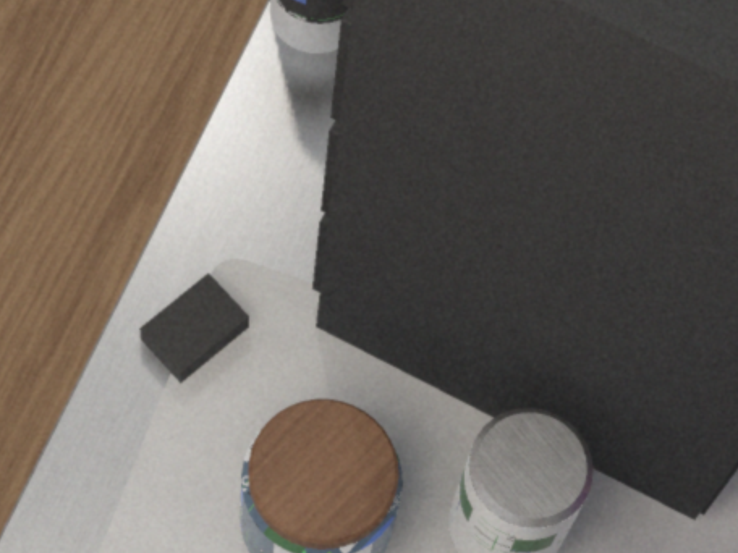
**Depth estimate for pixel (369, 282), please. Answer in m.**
1.239 metres

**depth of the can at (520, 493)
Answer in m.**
1.187 metres

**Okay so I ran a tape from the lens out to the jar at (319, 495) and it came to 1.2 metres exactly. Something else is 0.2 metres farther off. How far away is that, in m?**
1.4 metres

